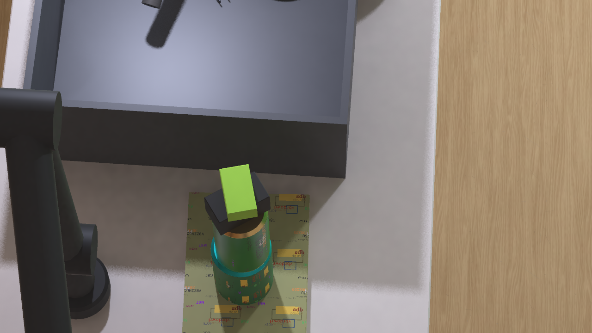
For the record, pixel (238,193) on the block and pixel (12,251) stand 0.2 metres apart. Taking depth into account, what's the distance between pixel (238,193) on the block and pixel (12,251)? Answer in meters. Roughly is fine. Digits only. 0.2
